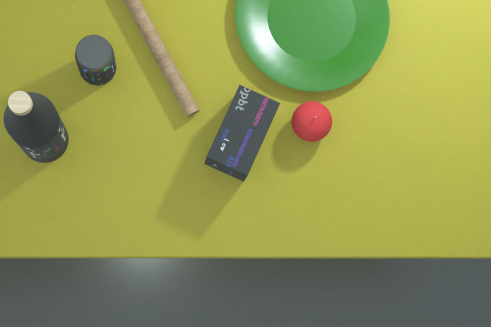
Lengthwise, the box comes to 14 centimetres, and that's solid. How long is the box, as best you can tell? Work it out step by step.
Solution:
Physical span = 14.0 cm (your figure)
So the length is 14.0 cm.
